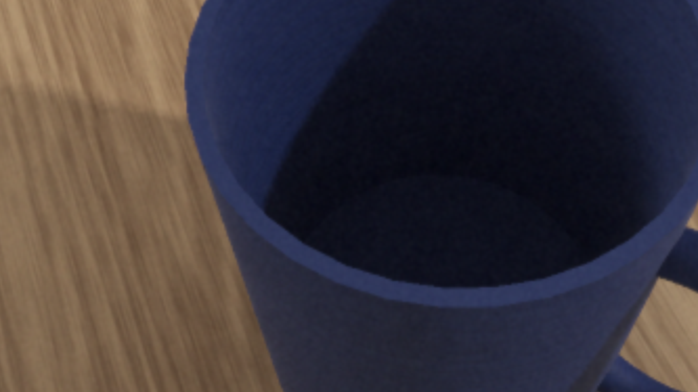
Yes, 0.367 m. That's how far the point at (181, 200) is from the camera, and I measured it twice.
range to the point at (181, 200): 0.367 m.
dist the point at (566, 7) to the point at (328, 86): 0.077 m.
